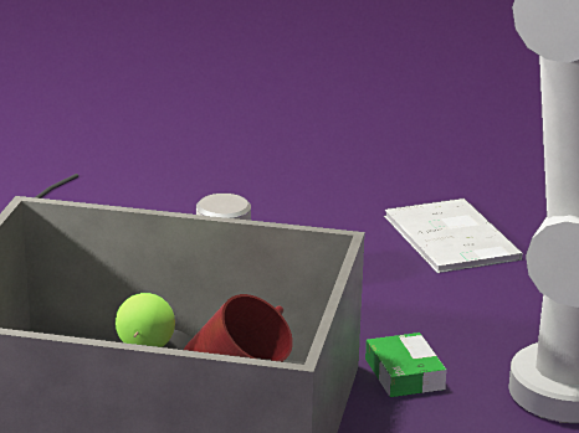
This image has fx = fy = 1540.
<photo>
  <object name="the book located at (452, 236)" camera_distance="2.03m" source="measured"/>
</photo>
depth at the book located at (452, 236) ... 2.03m
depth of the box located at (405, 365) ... 1.71m
